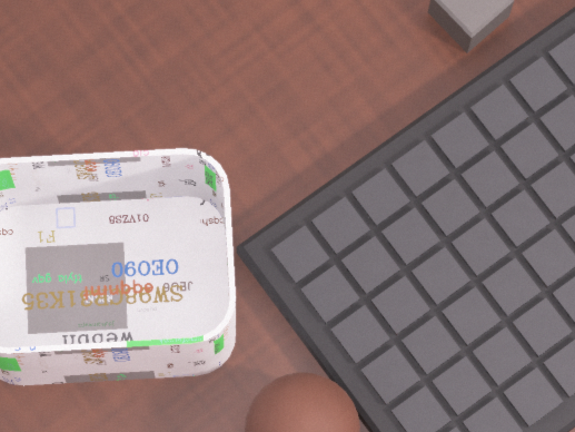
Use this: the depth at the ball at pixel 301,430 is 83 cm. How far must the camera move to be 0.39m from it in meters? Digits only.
0.44
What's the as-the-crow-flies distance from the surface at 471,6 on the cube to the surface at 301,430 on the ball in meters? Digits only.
0.162
